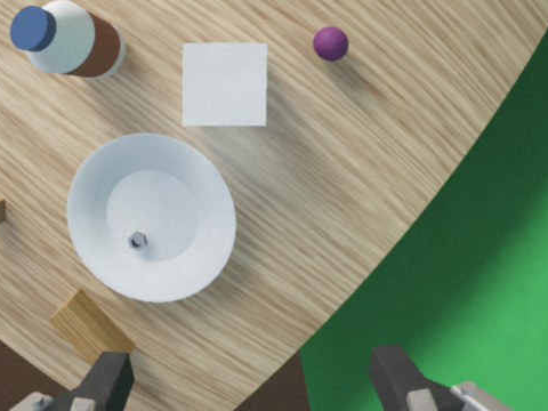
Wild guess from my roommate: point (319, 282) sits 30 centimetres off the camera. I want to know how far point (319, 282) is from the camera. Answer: Around 37.3 centimetres
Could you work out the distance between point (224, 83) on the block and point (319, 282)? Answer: Around 21.6 centimetres
